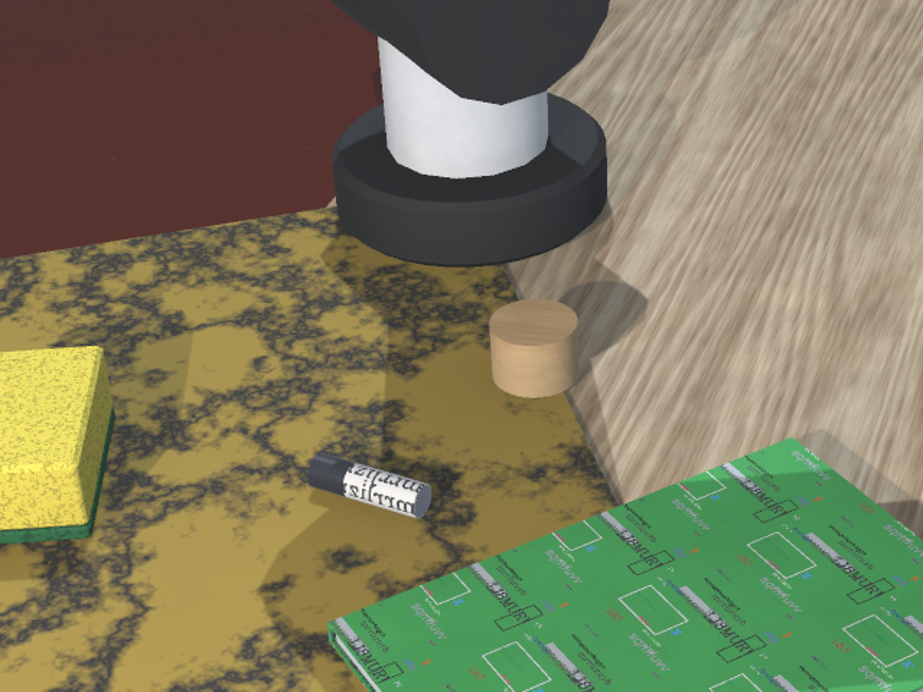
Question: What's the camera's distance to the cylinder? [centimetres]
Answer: 85.6 centimetres

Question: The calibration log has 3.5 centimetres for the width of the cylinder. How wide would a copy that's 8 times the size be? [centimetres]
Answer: 28 centimetres

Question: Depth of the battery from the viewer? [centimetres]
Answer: 75.2 centimetres

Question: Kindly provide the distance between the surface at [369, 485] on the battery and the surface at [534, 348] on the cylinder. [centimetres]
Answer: 9.4 centimetres

